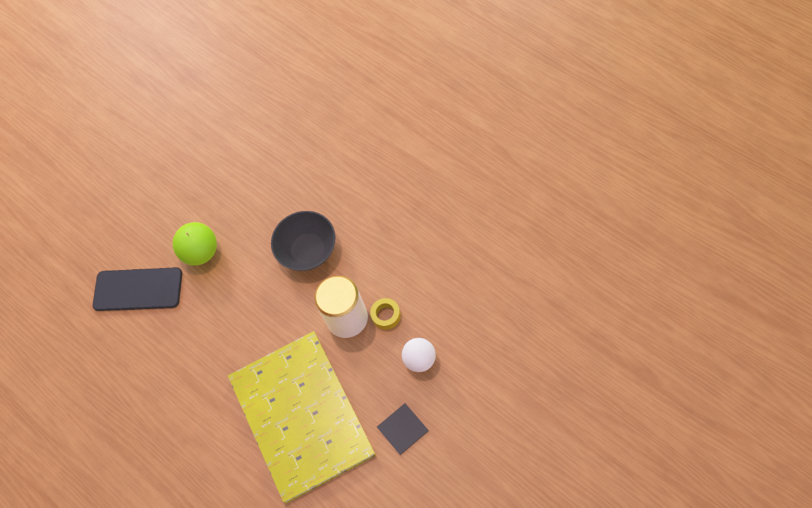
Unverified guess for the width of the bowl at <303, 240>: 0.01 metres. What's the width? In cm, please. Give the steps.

Depth: about 171.1 cm
Edges: (271, 240), (335, 240)
Span in the image = 335 - 271 = 64 px
Focal length: about 950 px
True span = depth * span in the image / focal length = 171.1 * 64 / 950 = 11.5 cm
